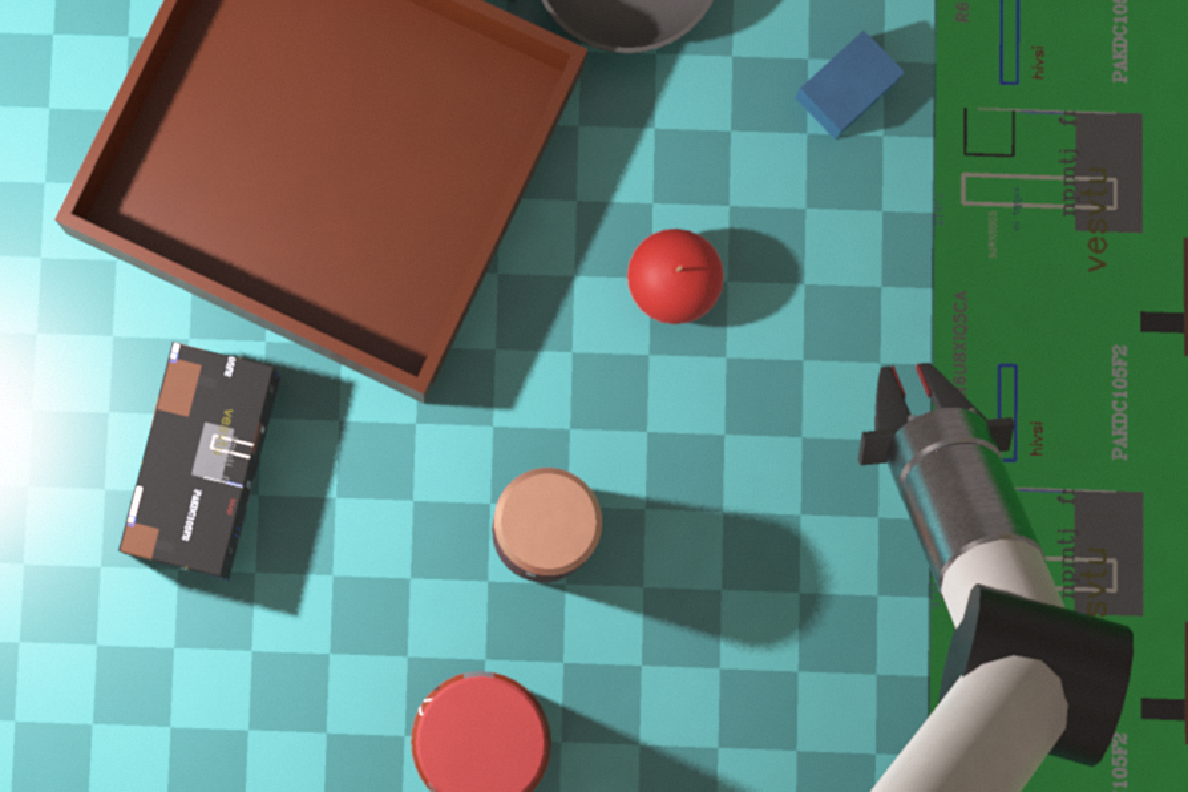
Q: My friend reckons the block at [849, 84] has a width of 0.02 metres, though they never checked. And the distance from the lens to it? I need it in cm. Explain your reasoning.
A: Real span ≈ 3.9 cm
Edge pixels: (829, 62), (869, 107)
Apparent span = √((869 − 829)² + (107 − 62)²) = 60 px
Focal length ≈ 3130 px
Depth = focal length × real span ÷ apparent span = 3130 × 3.9 ÷ 60 = 203.4 cm
